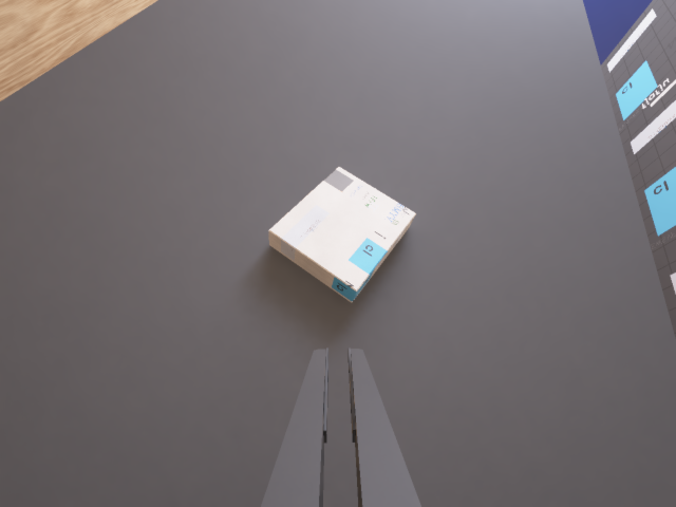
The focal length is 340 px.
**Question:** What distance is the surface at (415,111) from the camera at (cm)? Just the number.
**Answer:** 42.9

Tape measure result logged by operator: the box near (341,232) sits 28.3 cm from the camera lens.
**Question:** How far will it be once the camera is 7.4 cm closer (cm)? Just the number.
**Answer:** 20.9

